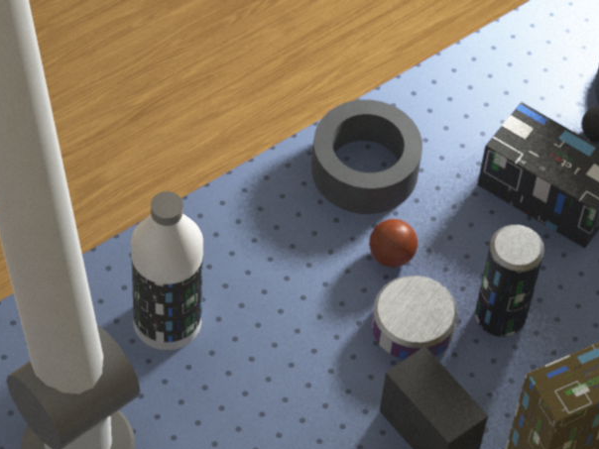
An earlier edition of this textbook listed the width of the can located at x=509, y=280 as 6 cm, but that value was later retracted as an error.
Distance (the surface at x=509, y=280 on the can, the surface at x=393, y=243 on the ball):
15 cm.
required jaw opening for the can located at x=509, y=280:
5 cm.
